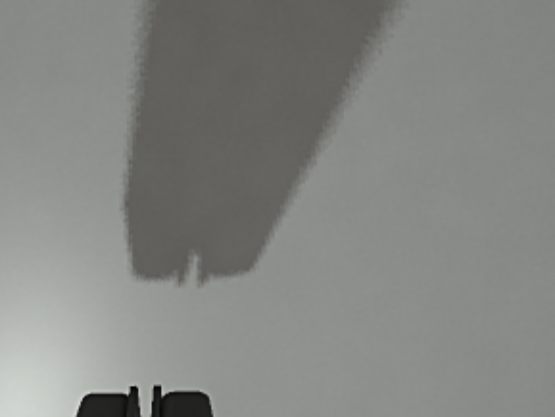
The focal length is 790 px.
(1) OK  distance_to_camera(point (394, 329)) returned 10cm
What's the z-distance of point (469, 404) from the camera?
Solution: Approx. 11cm
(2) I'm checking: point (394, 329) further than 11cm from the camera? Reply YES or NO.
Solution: NO
